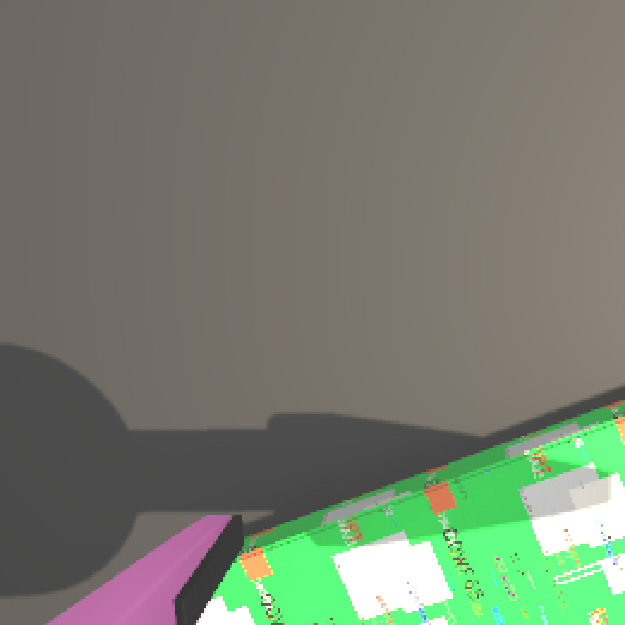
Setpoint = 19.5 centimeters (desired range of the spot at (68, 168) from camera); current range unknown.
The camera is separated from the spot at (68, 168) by 18.4 centimeters.
